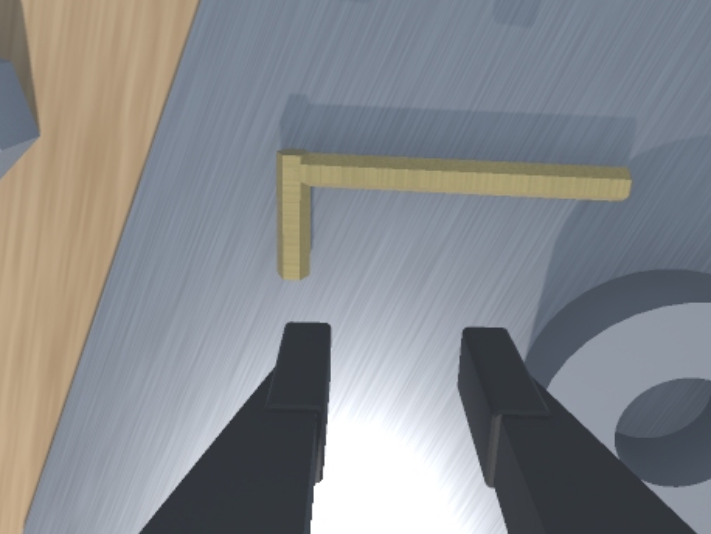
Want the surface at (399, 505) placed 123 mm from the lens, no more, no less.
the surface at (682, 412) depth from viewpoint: 176 mm.
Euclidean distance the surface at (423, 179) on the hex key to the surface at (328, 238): 30 mm.
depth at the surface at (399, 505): 194 mm.
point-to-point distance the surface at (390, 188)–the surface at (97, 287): 86 mm.
